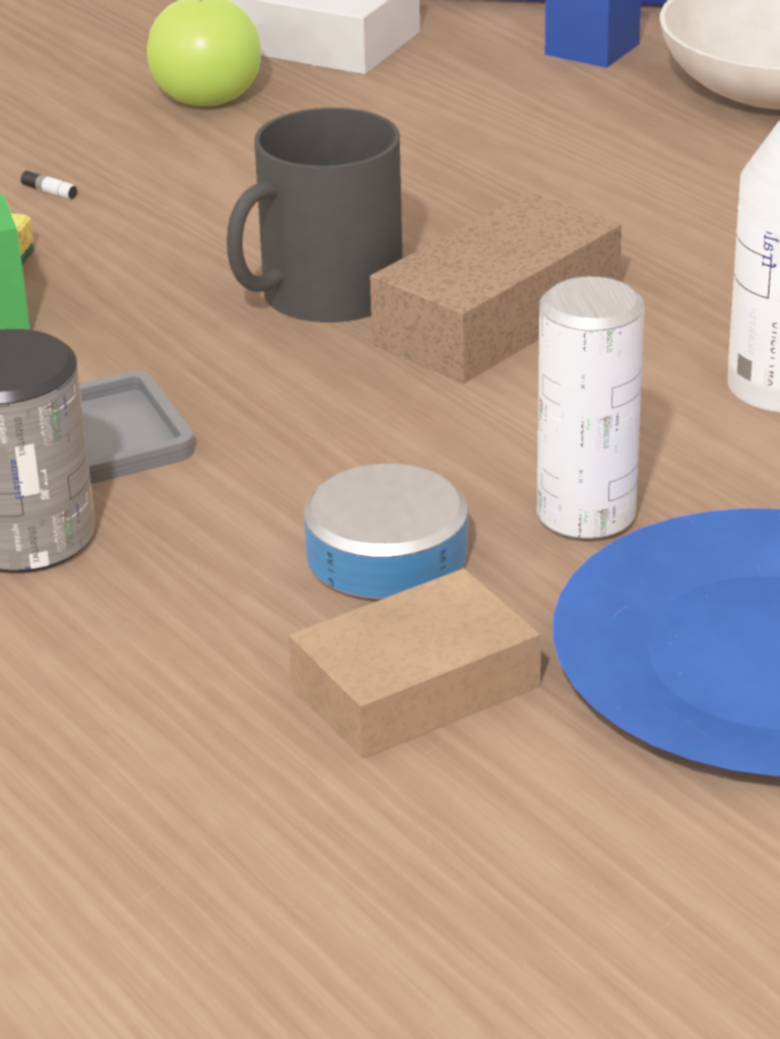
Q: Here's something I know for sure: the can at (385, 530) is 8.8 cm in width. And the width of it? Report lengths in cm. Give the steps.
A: True size = 8.8 cm (from the question)
Answer: 8.8 cm
